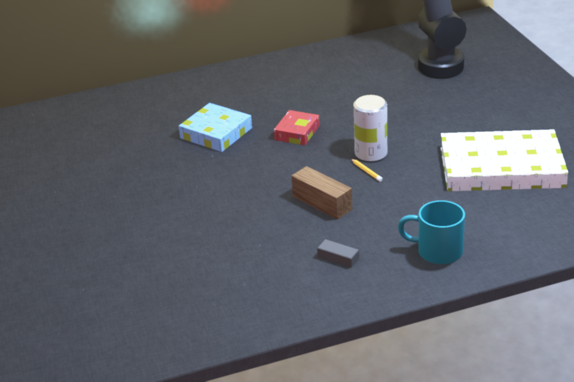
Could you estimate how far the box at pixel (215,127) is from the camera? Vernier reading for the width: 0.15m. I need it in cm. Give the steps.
Actual size = 15.0 cm (your figure)
Endpoints: (188, 118), (242, 135)
Size in the image = √((242 - 188)² + (135 - 118)²) = 57 px
Focal length ≈ 1090 px
Distance = focal length × actual size / size in the image = 1090 × 15.0 / 57 = 286.8 cm
